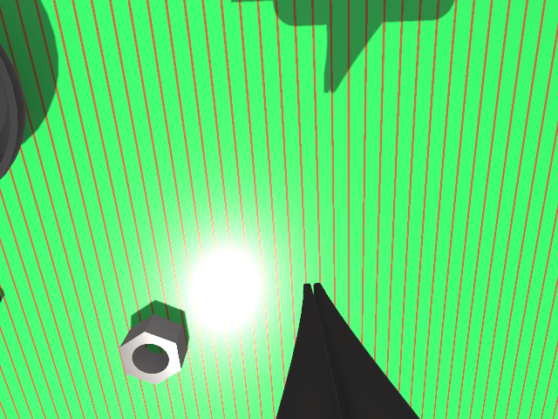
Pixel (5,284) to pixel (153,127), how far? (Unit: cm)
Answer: 13 centimetres
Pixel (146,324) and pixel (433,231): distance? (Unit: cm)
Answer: 17 centimetres
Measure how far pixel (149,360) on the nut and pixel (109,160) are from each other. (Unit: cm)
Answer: 12 centimetres
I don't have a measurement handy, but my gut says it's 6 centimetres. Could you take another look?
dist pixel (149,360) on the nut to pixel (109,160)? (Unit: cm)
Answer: 12 centimetres
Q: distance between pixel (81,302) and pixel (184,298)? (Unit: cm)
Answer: 6 centimetres
